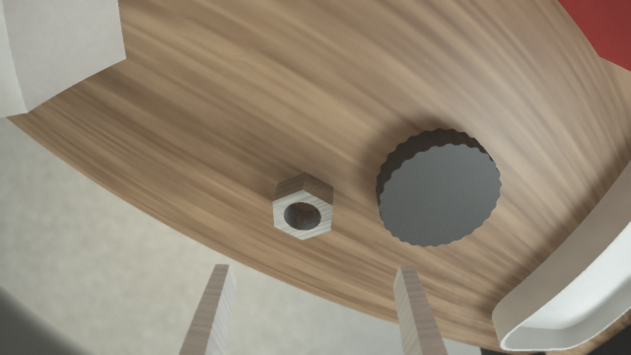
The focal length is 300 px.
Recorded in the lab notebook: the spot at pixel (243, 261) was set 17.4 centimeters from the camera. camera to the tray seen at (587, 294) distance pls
18.6 centimeters
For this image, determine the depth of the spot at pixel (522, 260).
16.2 centimeters
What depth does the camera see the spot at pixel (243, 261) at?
17.4 centimeters
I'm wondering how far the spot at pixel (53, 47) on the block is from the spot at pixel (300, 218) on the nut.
12.5 centimeters
